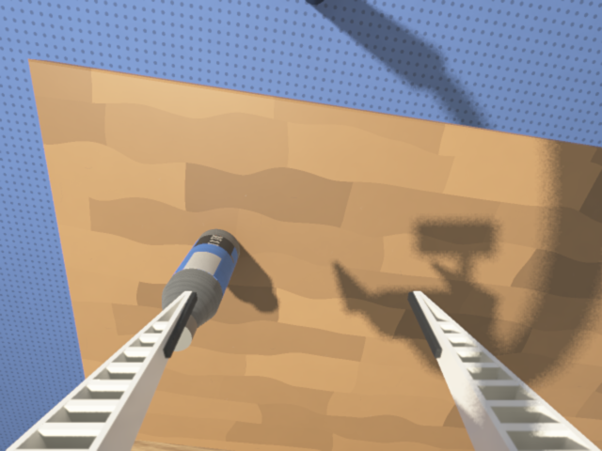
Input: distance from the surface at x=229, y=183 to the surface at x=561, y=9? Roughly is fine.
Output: about 1.3 m
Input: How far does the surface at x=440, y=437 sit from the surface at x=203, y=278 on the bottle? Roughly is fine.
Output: about 0.46 m
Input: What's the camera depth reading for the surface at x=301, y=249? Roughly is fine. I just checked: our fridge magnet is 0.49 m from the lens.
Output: about 0.37 m
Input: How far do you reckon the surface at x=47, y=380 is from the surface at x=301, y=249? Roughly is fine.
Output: about 2.11 m
